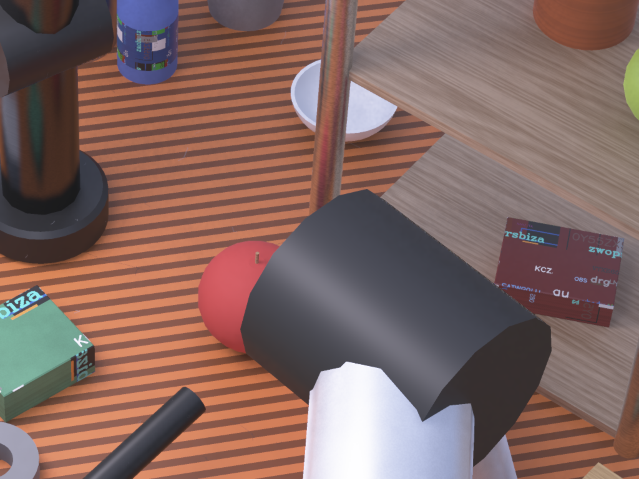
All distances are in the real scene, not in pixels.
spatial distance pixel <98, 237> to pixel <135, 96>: 16 cm
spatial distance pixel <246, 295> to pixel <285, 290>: 58 cm
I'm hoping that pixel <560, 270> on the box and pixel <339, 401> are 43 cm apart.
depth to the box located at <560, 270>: 184 cm
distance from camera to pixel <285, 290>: 118 cm
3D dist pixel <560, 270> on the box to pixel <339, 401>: 70 cm
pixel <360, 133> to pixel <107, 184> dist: 20 cm
